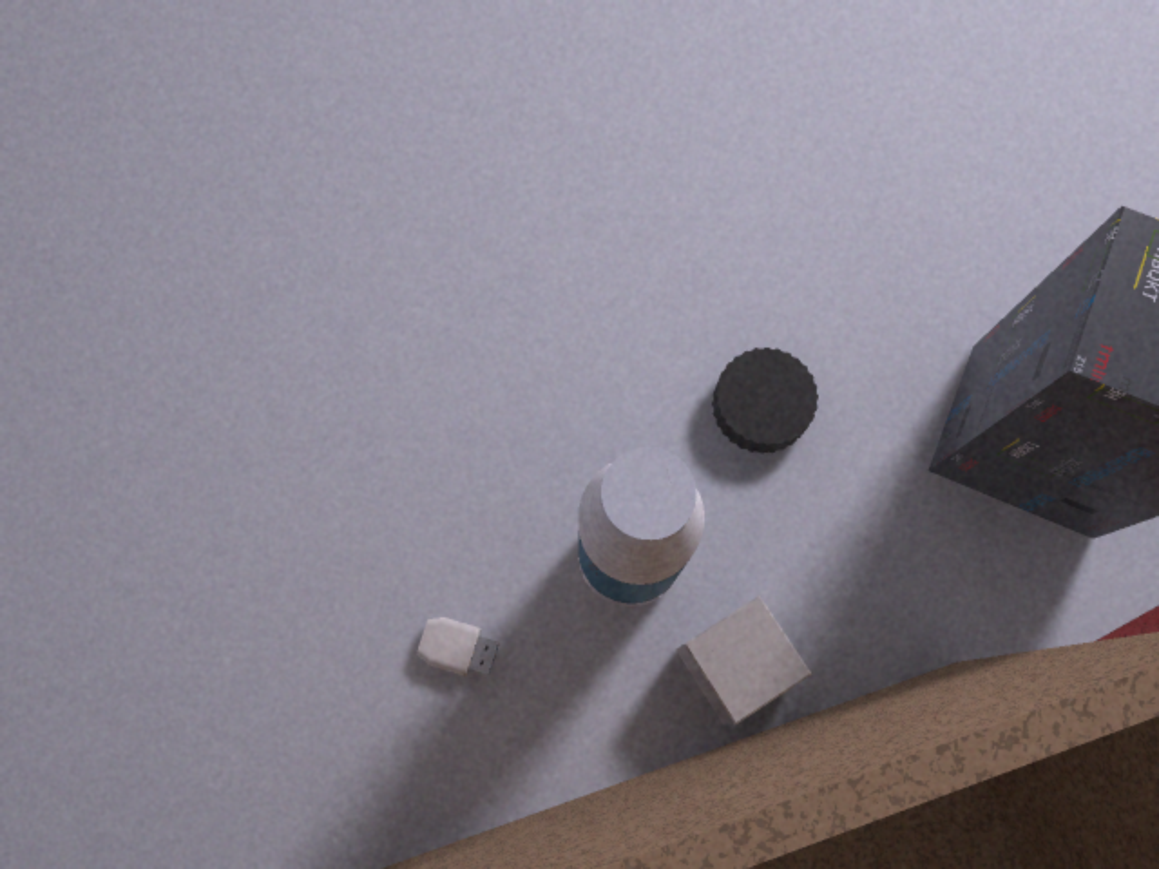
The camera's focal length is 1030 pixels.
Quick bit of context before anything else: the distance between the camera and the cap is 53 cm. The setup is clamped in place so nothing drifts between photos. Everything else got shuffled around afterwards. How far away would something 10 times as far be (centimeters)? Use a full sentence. That would be 530 cm.
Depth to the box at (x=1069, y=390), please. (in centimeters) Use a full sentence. Along the camera's viewing axis, the box at (x=1069, y=390) is 39.6 cm out.
